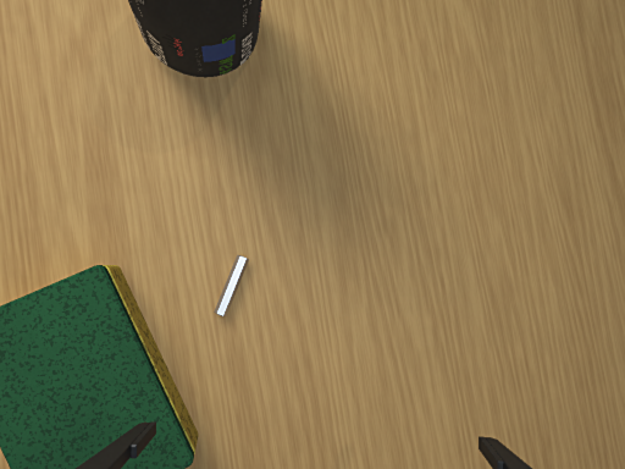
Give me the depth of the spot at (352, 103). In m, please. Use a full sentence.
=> Measured from the camera, the spot at (352, 103) is 0.239 meters away.
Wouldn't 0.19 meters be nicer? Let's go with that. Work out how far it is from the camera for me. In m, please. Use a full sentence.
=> Measured from the camera, the spot at (352, 103) is 0.239 meters away.
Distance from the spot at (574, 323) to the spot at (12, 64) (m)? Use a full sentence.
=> The vector from the spot at (12, 64) to the spot at (574, 323) has a length of 0.37 meters.
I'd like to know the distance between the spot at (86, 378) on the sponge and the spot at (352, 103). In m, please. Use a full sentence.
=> Measured in 3D, the distance from the spot at (86, 378) on the sponge to the spot at (352, 103) is 0.203 meters.
